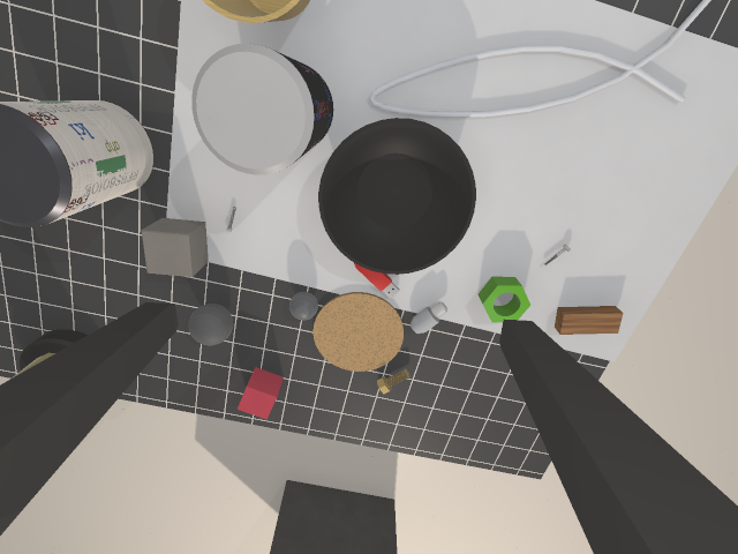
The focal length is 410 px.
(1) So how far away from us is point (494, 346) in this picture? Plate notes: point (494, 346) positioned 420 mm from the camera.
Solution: 420 mm
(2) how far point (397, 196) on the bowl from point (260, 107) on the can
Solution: 162 mm
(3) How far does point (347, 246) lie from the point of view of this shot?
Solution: 341 mm
